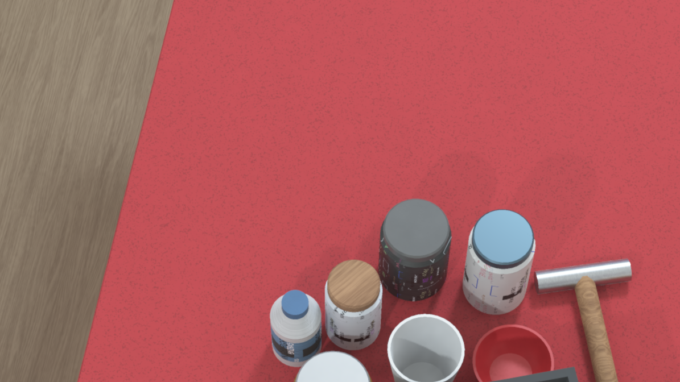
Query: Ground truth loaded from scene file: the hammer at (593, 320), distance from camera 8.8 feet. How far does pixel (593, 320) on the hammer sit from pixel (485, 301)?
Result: 0.5 feet
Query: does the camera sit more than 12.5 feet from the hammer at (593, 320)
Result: no
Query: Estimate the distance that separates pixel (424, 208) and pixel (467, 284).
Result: 0.4 feet
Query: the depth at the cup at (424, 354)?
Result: 8.7 feet
